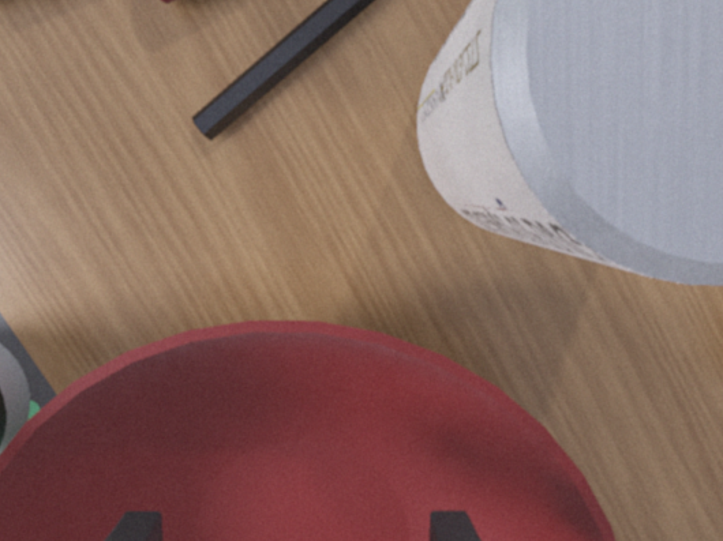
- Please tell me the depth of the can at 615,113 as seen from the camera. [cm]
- The camera is separated from the can at 615,113 by 9 cm.
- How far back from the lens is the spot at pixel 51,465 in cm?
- In camera coordinates, the spot at pixel 51,465 has a depth of 16.8 cm.
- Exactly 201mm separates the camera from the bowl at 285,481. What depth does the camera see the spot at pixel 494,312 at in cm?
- The distance from the camera to the spot at pixel 494,312 is 19.9 cm.
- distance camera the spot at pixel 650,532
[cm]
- The camera sees the spot at pixel 650,532 at a depth of 21 cm.
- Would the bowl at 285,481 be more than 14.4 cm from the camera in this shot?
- Yes.
